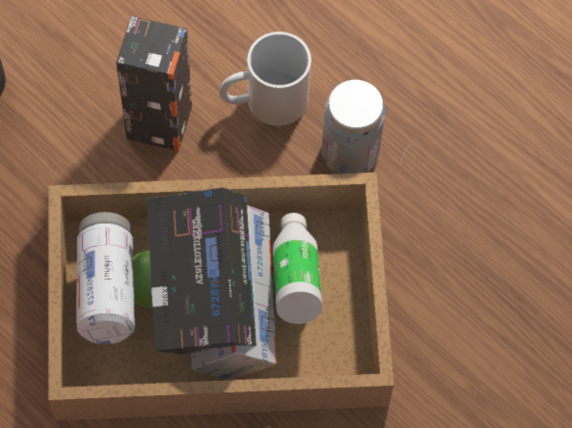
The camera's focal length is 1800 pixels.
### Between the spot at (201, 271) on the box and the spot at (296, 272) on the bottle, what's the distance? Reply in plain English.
approx 0.11 metres

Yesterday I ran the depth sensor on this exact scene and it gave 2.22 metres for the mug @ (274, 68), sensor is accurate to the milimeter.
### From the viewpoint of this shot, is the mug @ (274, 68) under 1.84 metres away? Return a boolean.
False

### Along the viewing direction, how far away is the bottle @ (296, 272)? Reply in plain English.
The camera is 2.01 metres from the bottle @ (296, 272).

